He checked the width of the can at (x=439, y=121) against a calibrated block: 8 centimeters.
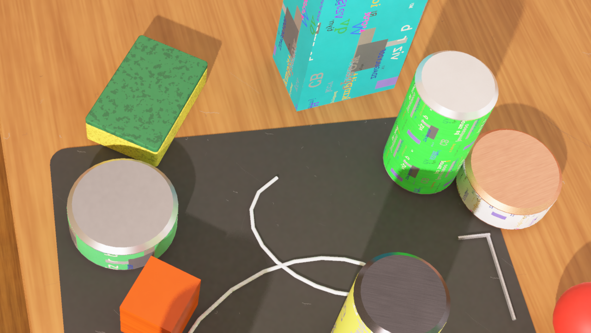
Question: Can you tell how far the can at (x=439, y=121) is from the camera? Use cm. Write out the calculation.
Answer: Actual size ≈ 8.0 cm (from the question)
Opposite edges: (402, 104), (475, 140)
Apparent size = √((475 − 402)² + (140 − 104)²) = 81 px
Focal length ≈ 950 px
Distance from the camera = focal length × actual size ÷ apparent size = 950 × 8.0 ÷ 81 = 93.8 cm
